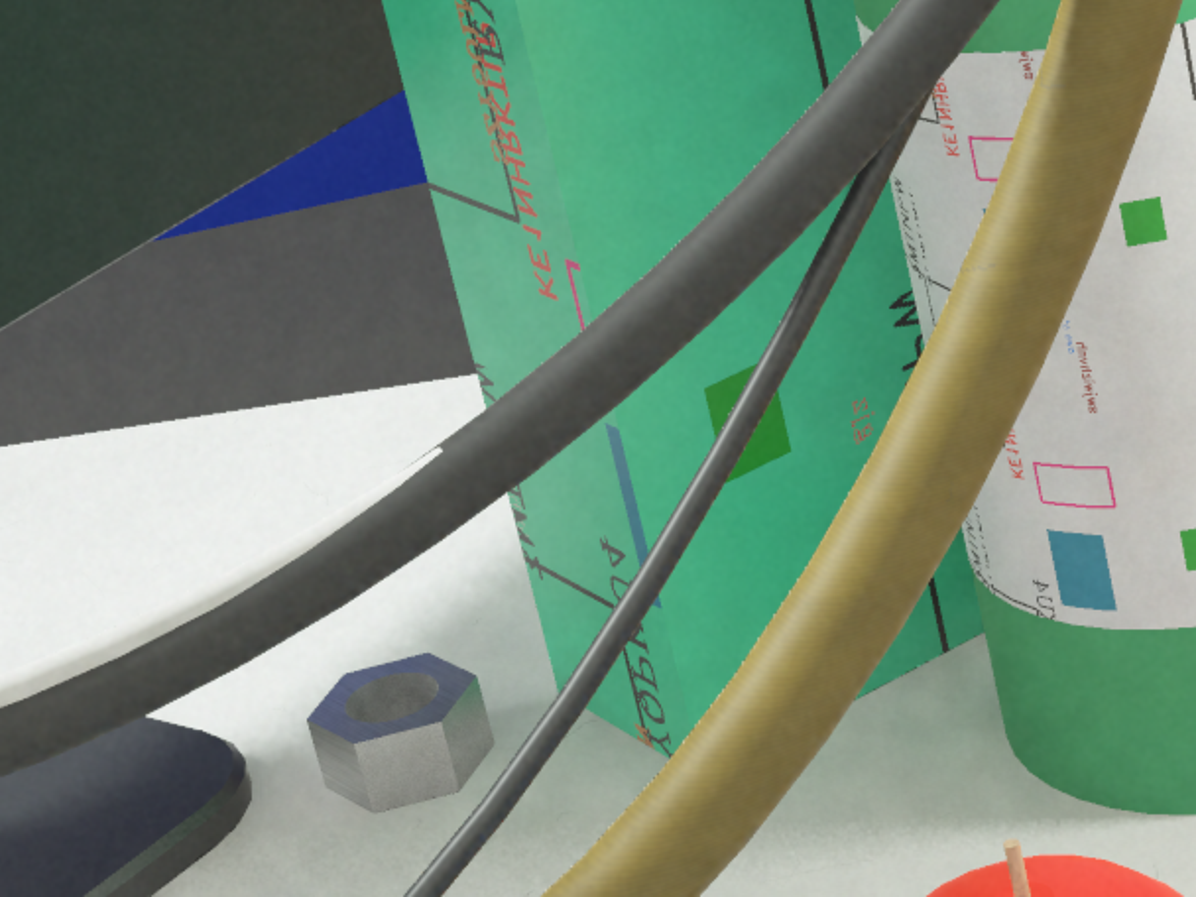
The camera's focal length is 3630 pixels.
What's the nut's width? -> Just about 36 mm.
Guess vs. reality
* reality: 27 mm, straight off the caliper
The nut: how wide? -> 27 mm wide.
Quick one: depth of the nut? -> 558 mm.
